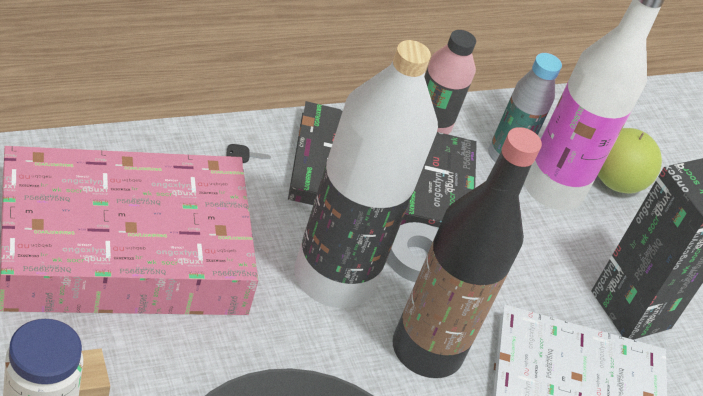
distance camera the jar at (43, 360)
101.3 centimeters
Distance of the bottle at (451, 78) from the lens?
145.7 centimeters
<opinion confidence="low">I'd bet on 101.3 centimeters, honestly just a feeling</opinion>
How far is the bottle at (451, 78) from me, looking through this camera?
145.7 centimeters
